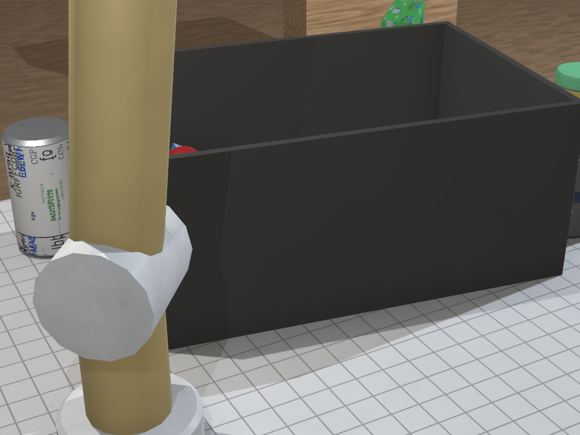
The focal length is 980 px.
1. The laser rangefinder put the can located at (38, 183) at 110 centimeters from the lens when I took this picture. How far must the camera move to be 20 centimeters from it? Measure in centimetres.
That comes to 90 centimeters.
